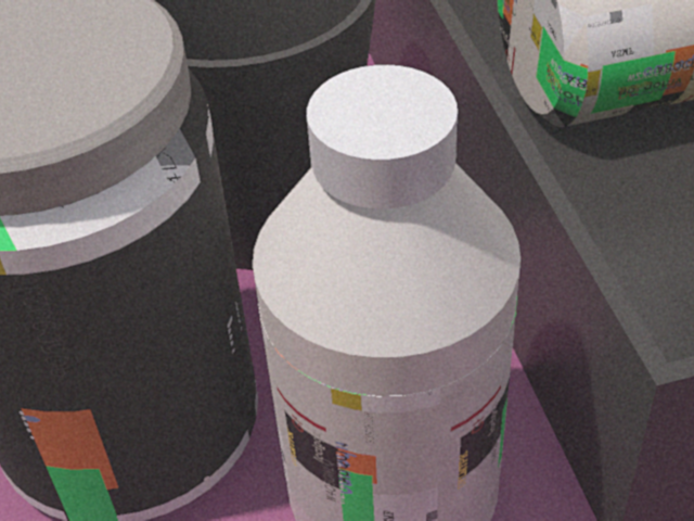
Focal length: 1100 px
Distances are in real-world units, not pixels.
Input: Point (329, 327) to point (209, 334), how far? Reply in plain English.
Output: About 0.056 metres, straight-line.
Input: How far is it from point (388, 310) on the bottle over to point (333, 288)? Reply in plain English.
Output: Roughly 0.012 metres.
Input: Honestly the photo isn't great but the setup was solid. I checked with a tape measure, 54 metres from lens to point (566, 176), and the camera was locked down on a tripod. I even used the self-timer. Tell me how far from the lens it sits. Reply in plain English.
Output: Roughly 0.398 metres. The 54 metres figure must have the wrong number or unit.
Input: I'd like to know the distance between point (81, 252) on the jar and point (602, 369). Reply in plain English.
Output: roughly 0.13 metres
